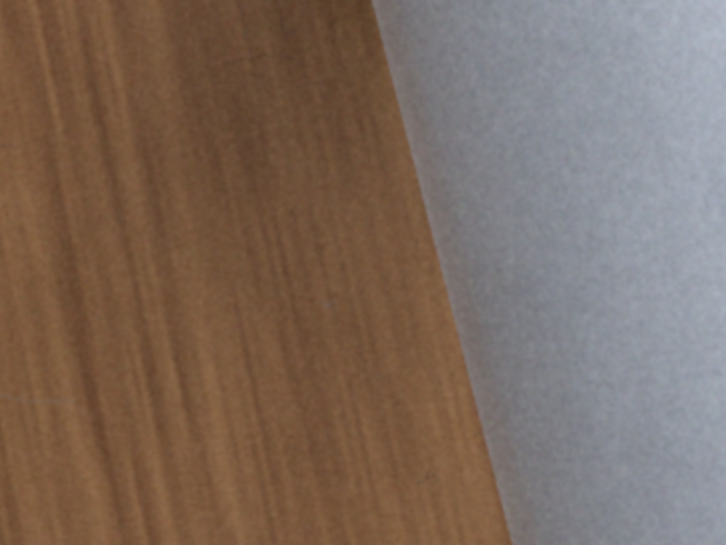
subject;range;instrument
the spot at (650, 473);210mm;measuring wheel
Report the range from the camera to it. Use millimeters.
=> 210
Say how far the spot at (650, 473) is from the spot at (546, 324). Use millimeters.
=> 17
